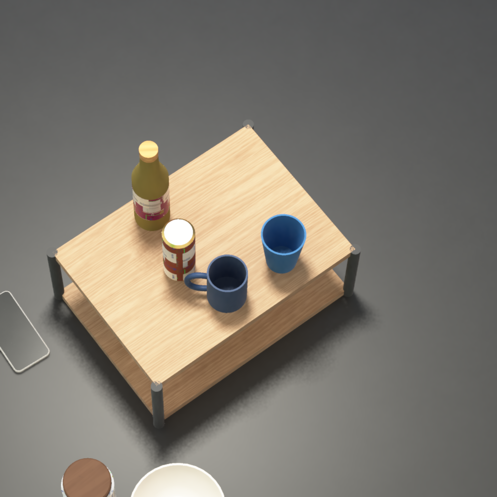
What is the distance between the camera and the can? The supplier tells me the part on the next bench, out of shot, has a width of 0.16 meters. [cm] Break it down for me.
Actual size ≈ 5.1 cm
Opposite edges: (162, 250), (195, 249)
Apparent size = √((195 - 162)² + (250 - 249)²) = 33 px
Focal length ≈ 1830 px
Distance from the camera = focal length × actual size / apparent size = 1830 × 5.1 / 33 = 282.8 cm
